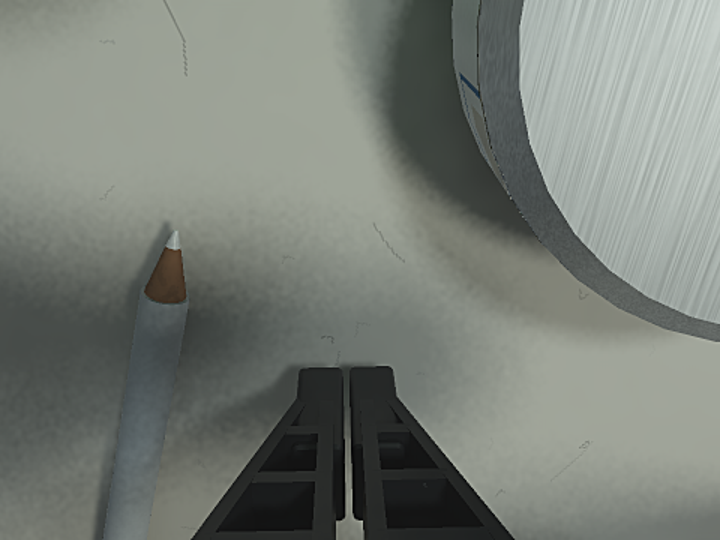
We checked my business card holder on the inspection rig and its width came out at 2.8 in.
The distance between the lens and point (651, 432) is 5.9 in.
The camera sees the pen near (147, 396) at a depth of 5.4 in.
